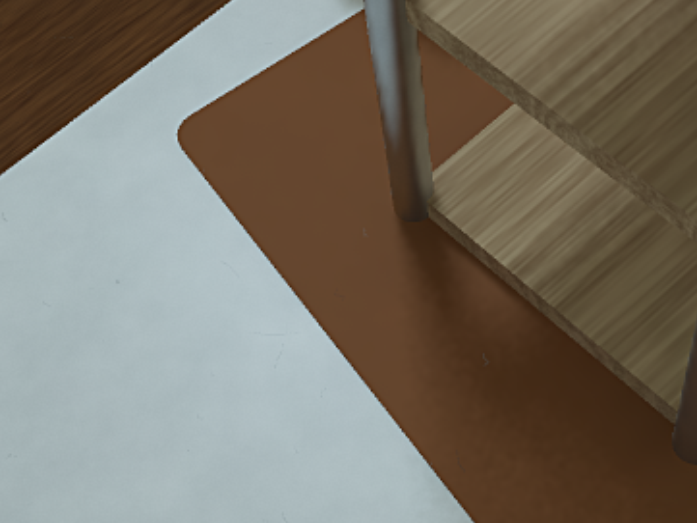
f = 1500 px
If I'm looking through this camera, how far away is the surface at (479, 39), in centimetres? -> 59.2 centimeters
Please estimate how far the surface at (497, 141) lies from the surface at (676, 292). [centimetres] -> 11.8 centimeters
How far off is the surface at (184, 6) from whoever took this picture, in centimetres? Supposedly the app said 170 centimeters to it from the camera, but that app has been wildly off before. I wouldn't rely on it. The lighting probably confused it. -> 119.4 centimeters
